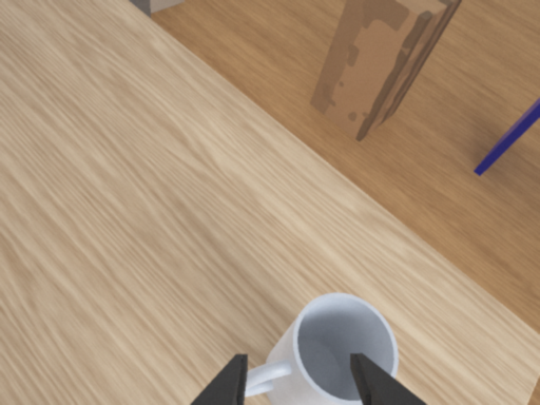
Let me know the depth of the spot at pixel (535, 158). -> 188.5 cm
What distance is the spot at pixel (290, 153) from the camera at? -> 50.7 cm
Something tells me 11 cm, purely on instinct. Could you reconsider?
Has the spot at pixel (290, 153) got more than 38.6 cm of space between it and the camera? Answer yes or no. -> yes
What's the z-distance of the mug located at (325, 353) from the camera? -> 37 cm
